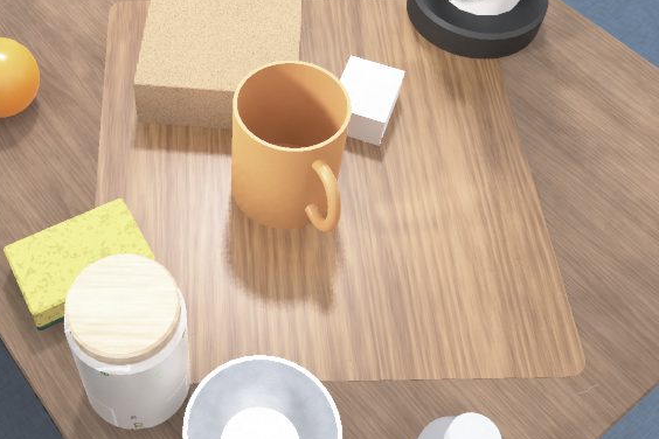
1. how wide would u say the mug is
~8 centimeters
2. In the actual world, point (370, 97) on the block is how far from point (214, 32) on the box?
~15 centimeters
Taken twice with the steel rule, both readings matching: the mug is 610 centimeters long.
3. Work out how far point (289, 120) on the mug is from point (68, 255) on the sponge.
~22 centimeters
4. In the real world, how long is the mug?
I think there's been a mix-up: it looks like 14 centimeters, not 610 centimeters.
